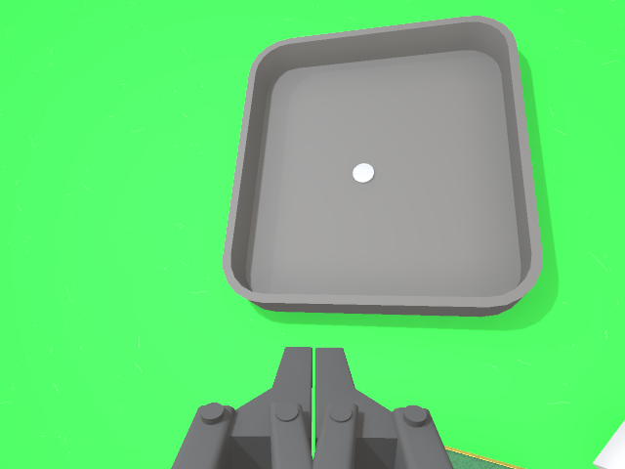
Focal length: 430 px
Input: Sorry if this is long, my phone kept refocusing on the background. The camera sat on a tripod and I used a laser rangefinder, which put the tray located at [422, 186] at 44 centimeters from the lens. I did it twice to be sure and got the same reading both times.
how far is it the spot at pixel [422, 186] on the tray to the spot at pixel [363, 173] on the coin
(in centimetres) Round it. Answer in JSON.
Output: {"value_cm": 6}
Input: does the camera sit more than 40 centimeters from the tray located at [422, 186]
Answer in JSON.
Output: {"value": true}
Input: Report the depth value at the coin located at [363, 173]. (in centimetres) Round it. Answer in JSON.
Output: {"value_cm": 46}
